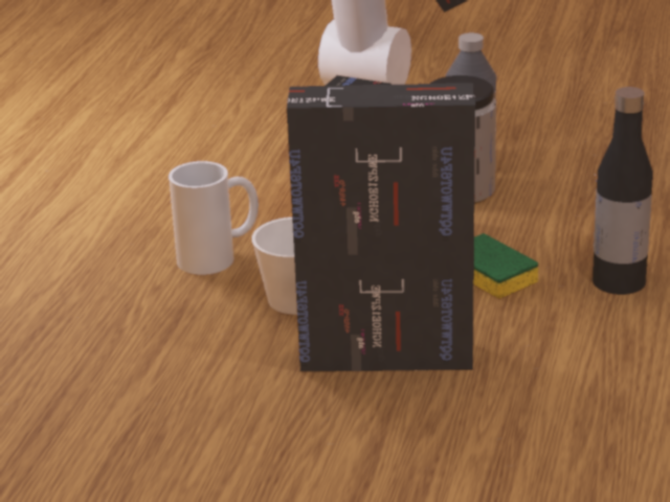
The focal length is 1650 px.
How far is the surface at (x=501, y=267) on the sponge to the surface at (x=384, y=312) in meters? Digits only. 0.22
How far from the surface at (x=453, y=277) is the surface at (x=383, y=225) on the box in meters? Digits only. 0.09
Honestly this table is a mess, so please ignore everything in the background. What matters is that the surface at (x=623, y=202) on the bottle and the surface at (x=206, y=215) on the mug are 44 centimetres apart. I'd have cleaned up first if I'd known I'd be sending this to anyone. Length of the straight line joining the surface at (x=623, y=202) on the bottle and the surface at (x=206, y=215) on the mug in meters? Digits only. 0.44
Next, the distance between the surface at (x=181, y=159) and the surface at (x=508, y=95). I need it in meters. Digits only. 0.45
